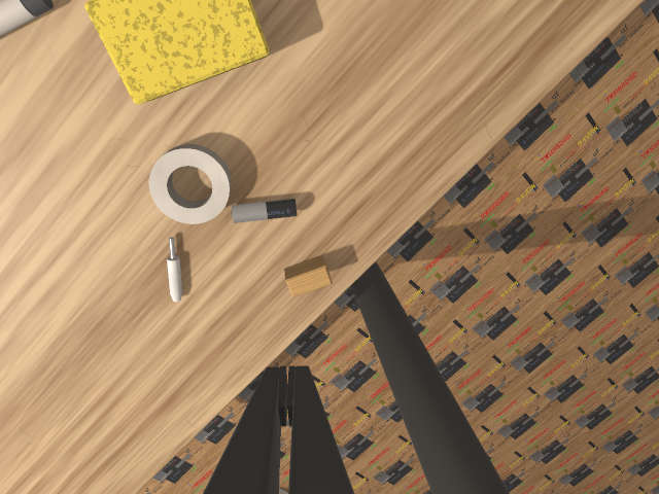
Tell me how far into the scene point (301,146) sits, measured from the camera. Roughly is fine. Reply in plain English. The camera sees point (301,146) at a depth of 33 cm.
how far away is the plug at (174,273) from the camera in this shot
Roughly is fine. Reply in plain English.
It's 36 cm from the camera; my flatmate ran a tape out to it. Along the camera's viewing axis, the plug at (174,273) is 36 cm out.
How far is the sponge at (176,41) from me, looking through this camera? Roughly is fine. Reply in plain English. Relative to the camera, the sponge at (176,41) sits at a depth of 27 cm.
